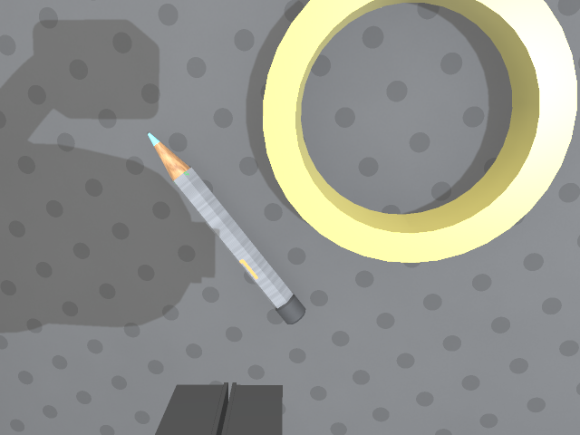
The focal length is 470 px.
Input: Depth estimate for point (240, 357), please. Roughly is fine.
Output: 21 cm, roughly.
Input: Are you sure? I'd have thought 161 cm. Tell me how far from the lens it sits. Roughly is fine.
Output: About 21 cm from the camera.
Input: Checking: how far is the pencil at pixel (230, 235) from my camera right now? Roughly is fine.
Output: Roughly 18 cm from the viewpoint.
